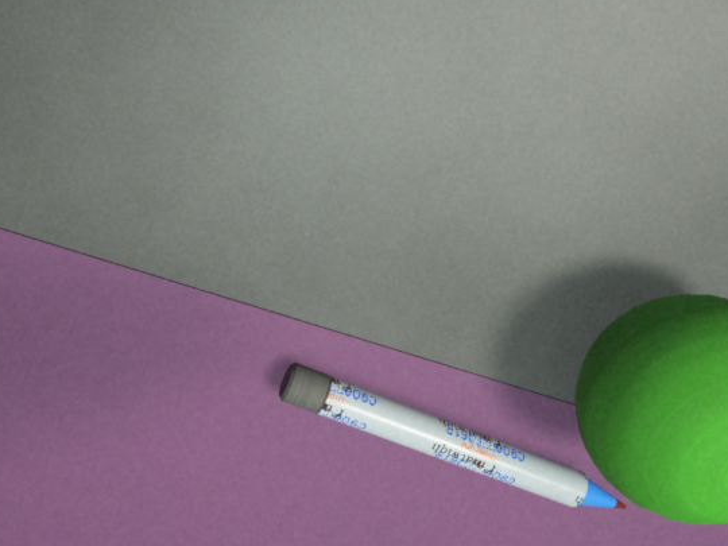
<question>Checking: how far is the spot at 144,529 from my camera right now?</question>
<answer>26.9 centimeters</answer>
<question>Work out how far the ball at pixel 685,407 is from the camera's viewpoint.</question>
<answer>19.6 centimeters</answer>
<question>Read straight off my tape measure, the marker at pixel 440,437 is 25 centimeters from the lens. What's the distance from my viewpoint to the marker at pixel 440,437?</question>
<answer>25 centimeters</answer>
